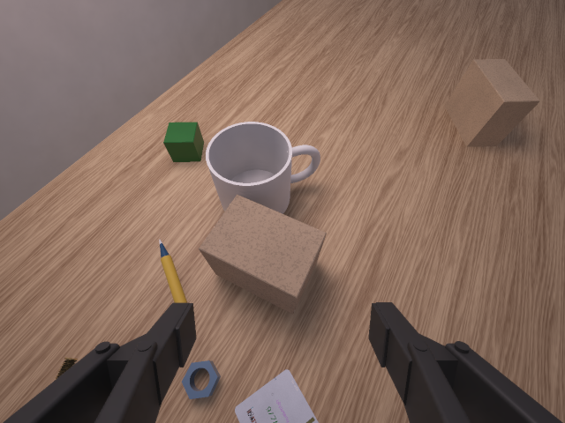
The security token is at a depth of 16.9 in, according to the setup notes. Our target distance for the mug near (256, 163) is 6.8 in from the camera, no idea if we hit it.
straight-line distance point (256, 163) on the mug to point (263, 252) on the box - 6.1 in
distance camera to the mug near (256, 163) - 13.2 in
